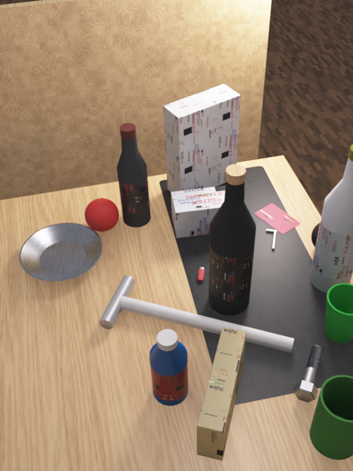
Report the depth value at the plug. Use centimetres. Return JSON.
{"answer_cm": 109.9}
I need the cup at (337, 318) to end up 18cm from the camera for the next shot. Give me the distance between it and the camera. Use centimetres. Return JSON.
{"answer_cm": 93.6}
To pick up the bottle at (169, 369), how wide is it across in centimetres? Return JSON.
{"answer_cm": 5.6}
